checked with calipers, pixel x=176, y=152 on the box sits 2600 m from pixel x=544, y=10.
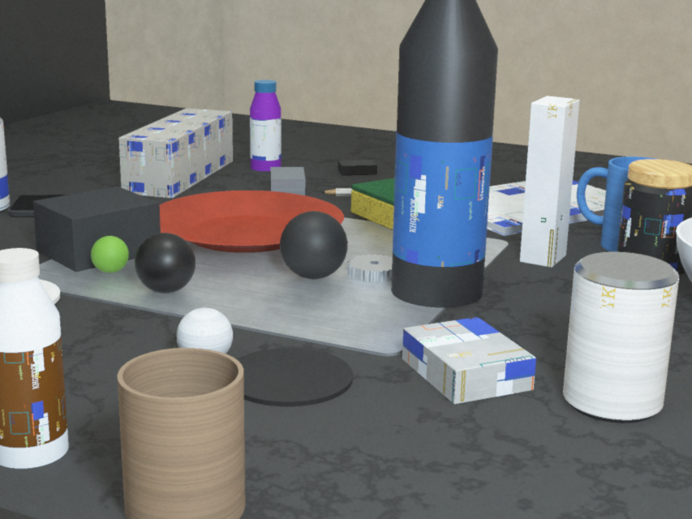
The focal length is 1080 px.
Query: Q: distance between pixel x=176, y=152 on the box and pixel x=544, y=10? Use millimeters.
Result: 2600 m can't be right. It looks like about 2576 mm.
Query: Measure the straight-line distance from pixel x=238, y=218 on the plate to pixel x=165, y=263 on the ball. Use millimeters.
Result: 266 mm
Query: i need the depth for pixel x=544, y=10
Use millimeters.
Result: 3659 mm
